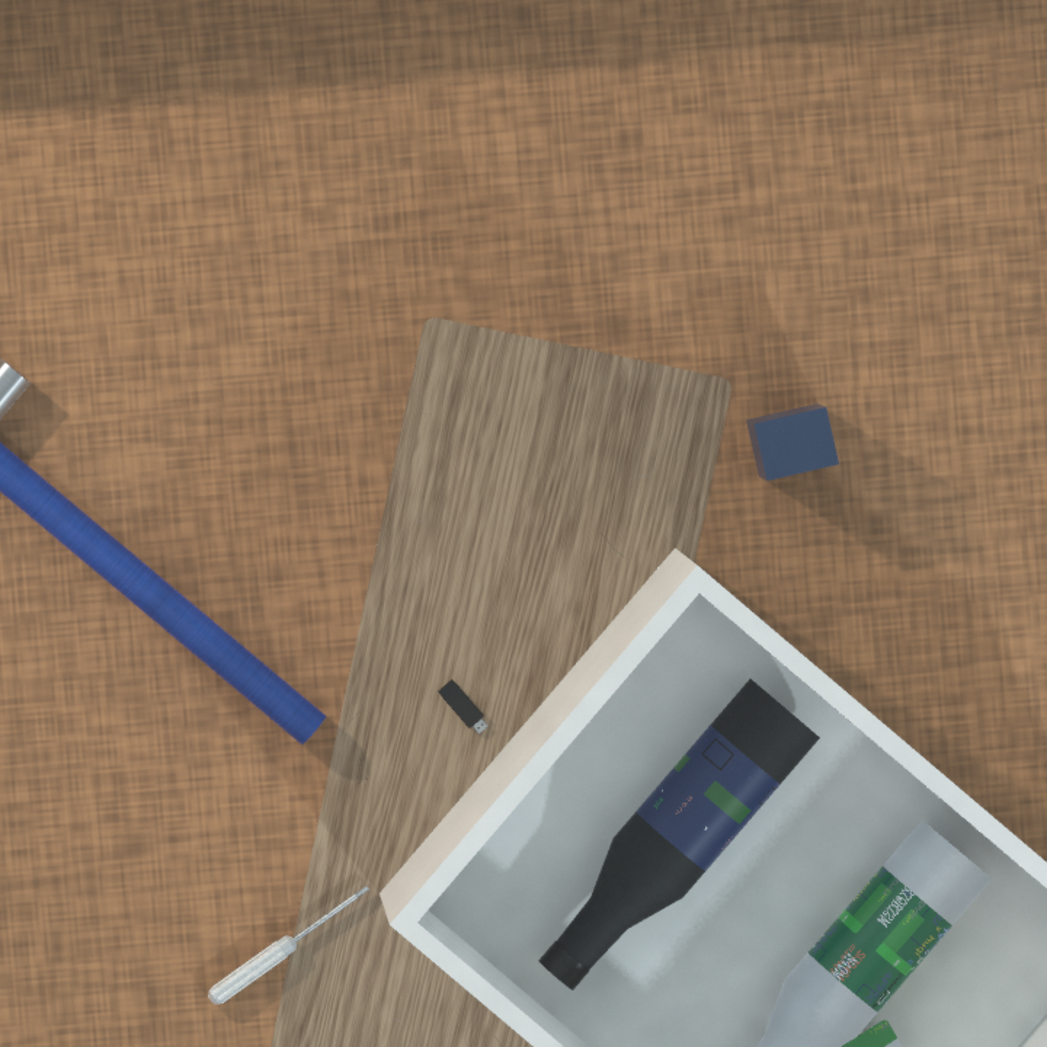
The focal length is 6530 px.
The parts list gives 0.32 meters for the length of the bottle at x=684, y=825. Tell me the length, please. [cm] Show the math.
Real span = 32.0 cm (given)
Answer: 32.0 cm
